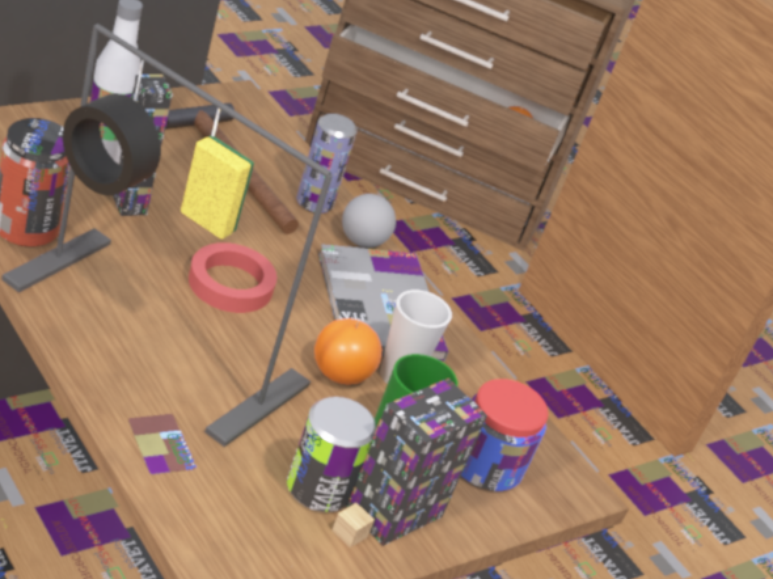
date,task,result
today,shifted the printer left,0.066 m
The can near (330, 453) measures 0.07 m across.
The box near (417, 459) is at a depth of 1.49 m.
